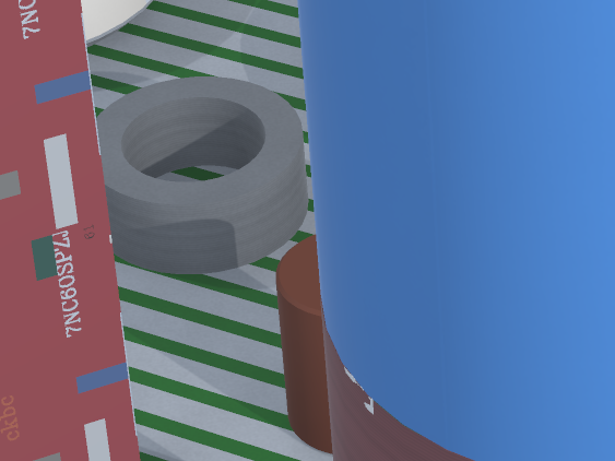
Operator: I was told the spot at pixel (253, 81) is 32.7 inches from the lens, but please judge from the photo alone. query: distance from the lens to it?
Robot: 29.5 inches.
